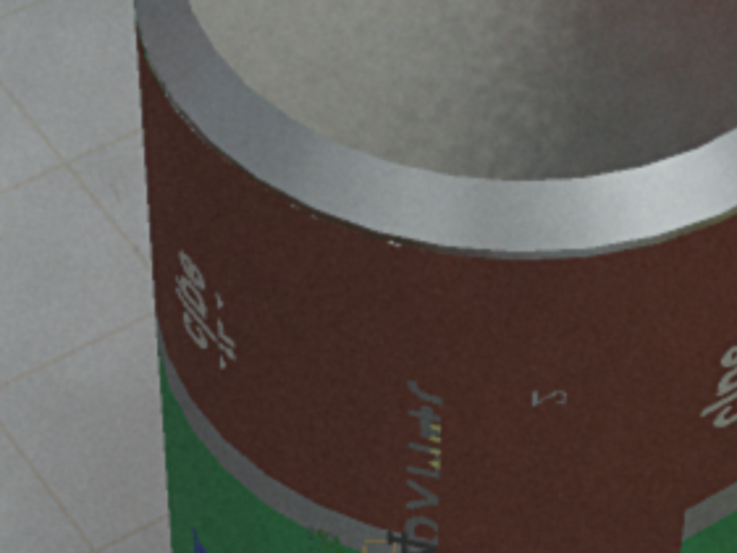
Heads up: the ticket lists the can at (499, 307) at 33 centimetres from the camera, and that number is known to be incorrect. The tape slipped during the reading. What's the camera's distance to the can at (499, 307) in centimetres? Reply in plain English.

Roughly 28.3 cm.

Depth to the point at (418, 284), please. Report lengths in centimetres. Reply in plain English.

About 28.3 cm.

